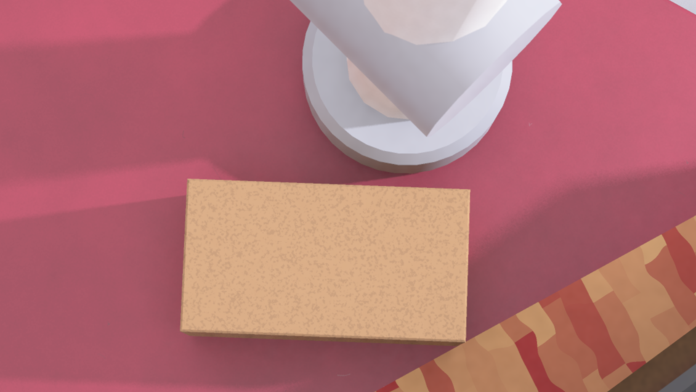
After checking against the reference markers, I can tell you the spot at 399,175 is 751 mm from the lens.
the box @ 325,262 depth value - 695 mm
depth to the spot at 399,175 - 751 mm
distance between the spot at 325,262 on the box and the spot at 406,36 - 141 mm
